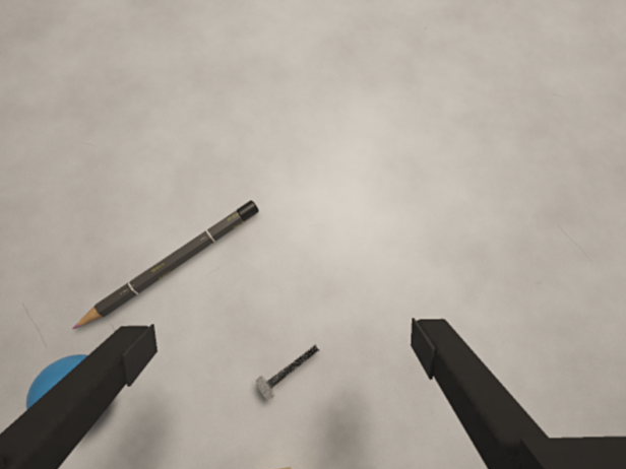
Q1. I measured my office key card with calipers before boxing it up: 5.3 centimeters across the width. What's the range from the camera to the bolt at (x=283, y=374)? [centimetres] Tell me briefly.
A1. 20.5 centimeters, roughly.

